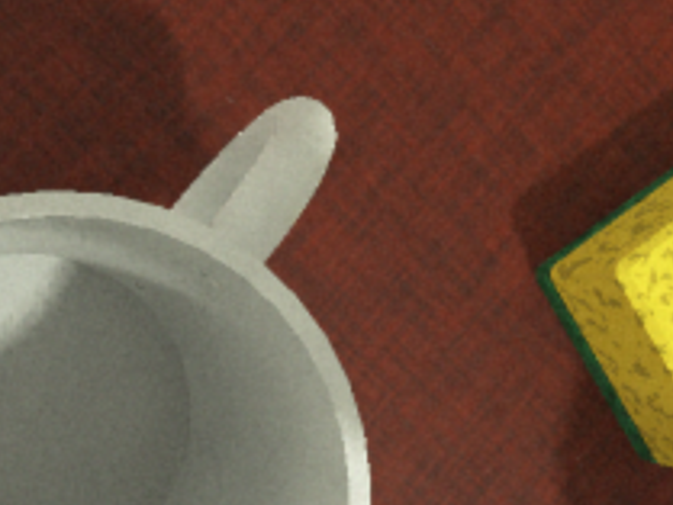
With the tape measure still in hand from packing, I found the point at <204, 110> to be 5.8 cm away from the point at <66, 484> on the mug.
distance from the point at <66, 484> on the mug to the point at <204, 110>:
5.8 cm
